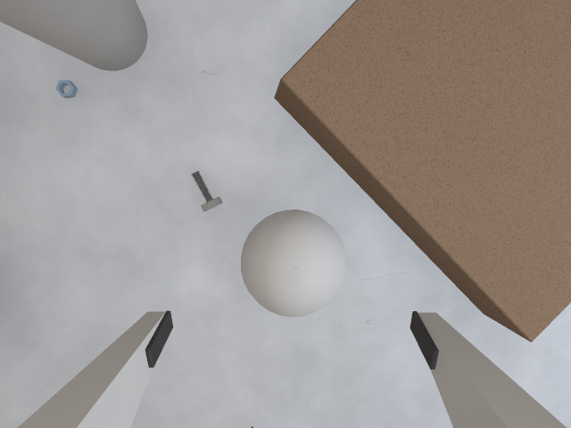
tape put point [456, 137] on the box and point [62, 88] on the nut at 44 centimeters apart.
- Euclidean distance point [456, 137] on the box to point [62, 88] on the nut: 44 centimeters
